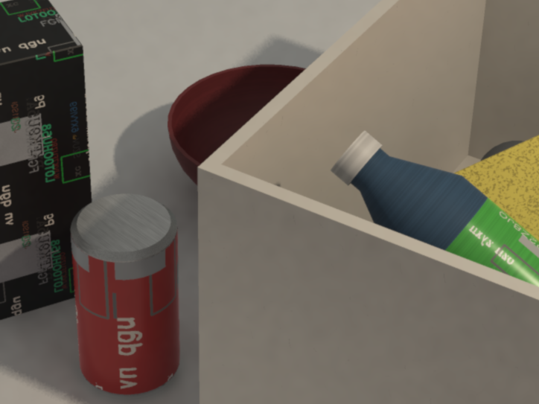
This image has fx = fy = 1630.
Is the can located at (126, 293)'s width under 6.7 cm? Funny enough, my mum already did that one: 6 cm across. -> Yes.
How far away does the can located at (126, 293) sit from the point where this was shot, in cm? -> ~94 cm.
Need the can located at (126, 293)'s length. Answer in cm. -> ~12.4 cm.
